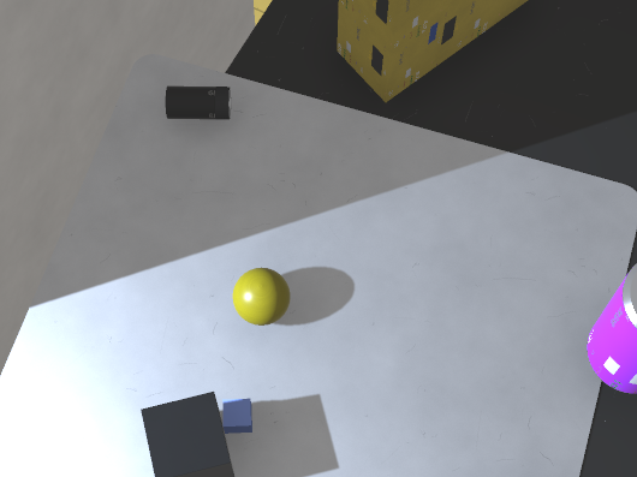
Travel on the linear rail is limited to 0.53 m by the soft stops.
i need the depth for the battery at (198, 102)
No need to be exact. ~0.97 m.
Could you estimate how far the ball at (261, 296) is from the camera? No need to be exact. ~0.89 m.
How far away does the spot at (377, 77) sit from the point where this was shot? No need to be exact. ~0.98 m.
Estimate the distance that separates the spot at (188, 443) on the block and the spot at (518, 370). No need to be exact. ~0.25 m.
